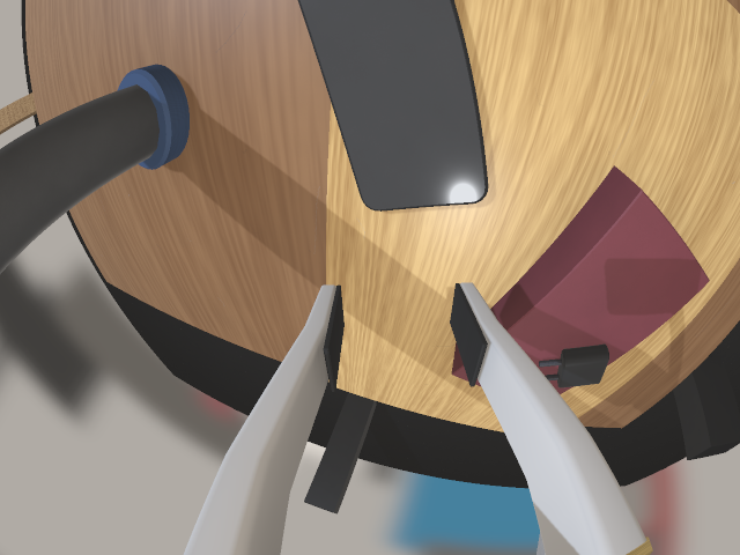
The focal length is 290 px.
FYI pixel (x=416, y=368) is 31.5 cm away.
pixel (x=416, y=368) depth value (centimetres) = 31.5
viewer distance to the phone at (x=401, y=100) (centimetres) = 13.9
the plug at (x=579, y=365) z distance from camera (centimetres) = 16.3
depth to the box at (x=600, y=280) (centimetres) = 13.5
